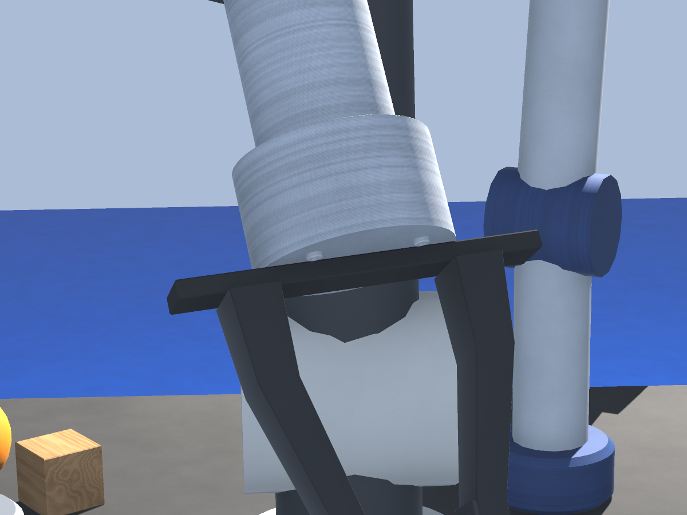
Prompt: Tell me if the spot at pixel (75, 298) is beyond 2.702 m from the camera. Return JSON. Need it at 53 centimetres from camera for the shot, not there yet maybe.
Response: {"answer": true}

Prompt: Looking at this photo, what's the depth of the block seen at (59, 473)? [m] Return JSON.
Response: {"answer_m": 0.963}

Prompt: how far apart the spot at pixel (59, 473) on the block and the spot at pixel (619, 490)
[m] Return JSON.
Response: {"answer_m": 0.333}

